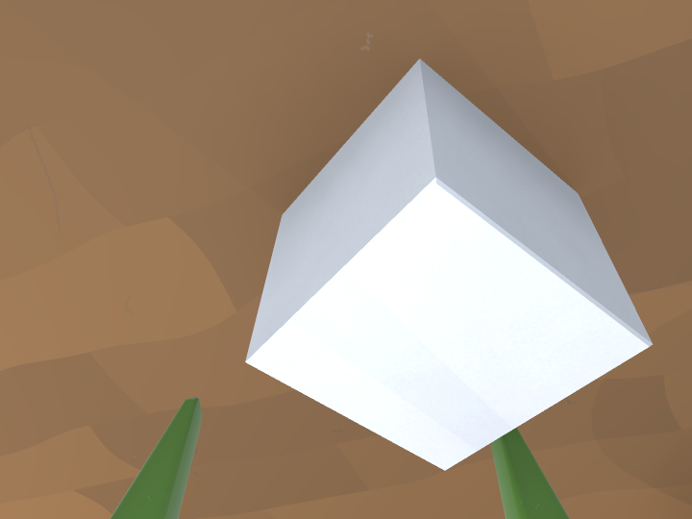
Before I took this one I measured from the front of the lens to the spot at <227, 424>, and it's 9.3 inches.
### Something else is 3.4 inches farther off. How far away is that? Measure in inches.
12.7 inches

